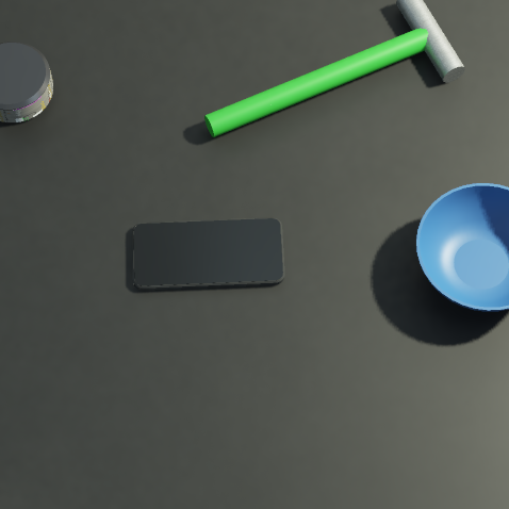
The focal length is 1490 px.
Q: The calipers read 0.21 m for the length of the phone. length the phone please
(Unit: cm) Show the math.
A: Physical span = 21.0 cm (from the question)
So the length is 21.0 cm.
